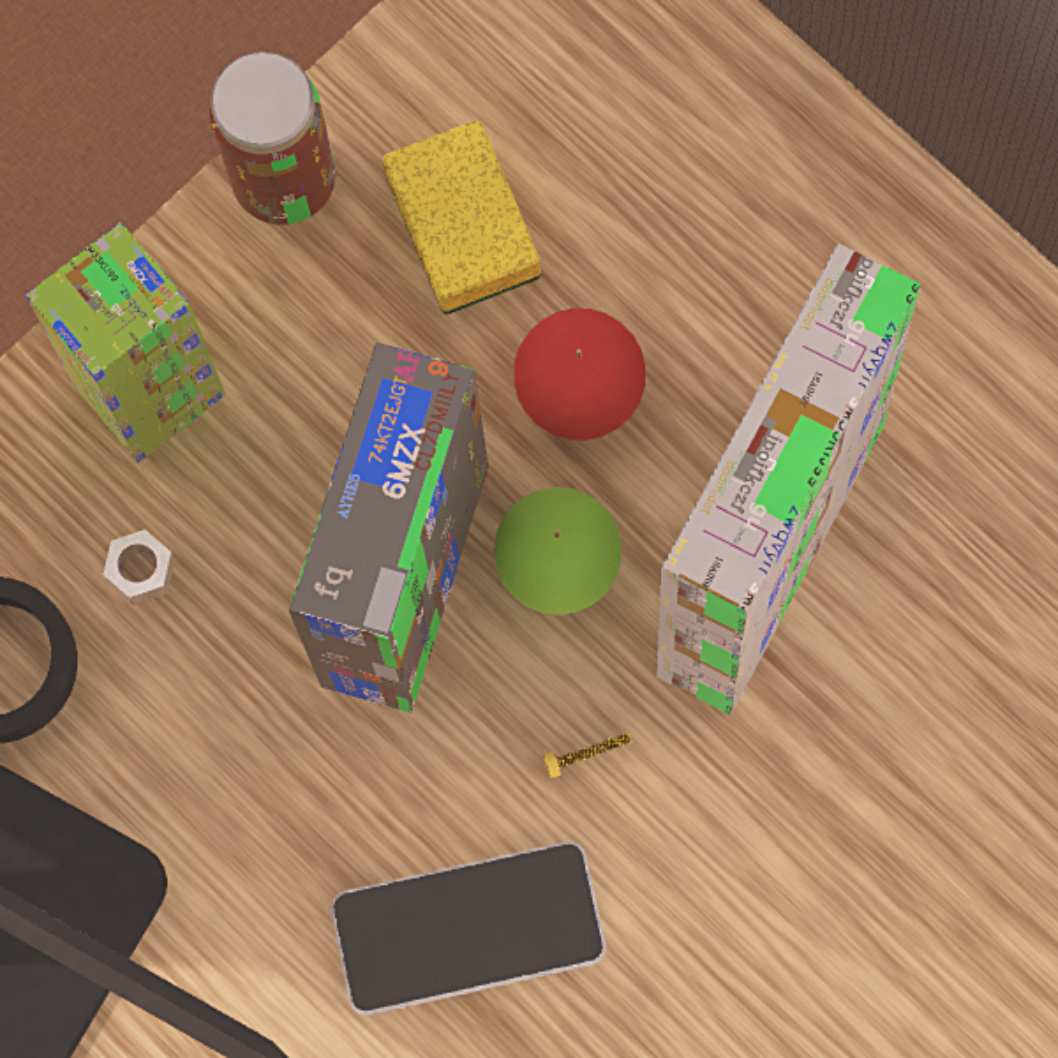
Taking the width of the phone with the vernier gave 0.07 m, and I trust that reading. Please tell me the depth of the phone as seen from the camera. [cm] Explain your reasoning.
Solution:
Real size = 7.0 cm (as stated)
Edges: (453, 866), (481, 988)
Size in the image = √((481 − 453)² + (988 − 866)²) = 125 px
Focal length ≈ 3380 px
Distance = focal length × real size ÷ size in the image = 3380 × 7.0 ÷ 125 = 189.3 cm
